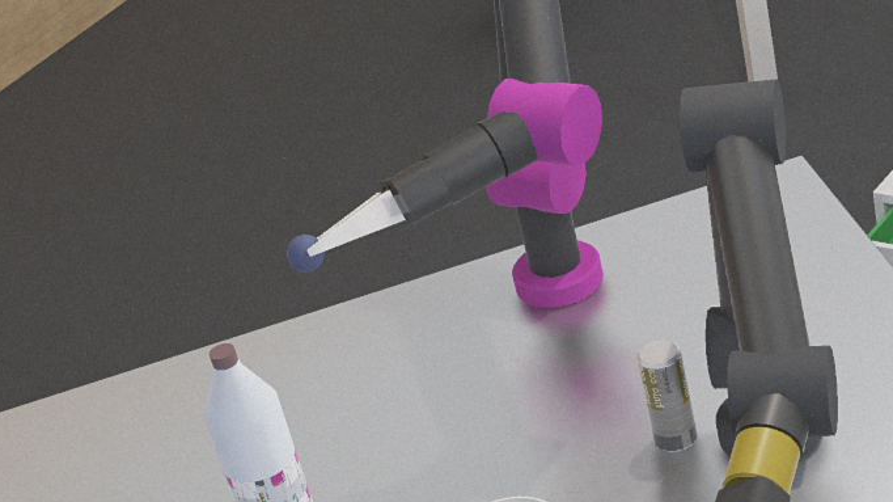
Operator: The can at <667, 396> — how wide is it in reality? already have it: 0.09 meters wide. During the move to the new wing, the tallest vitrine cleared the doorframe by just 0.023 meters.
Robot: 0.09 meters
